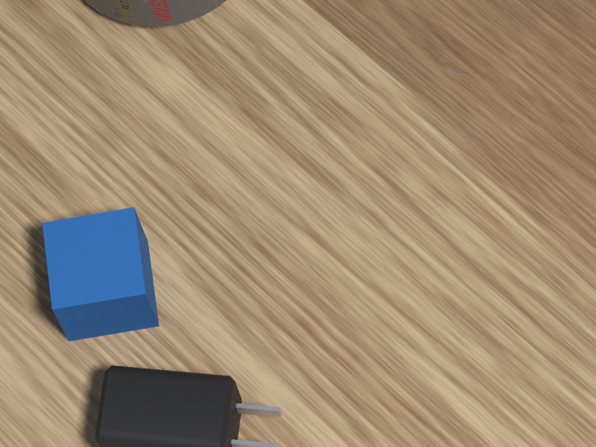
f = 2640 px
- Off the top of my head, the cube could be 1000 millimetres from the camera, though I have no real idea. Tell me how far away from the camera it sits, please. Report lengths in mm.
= 901
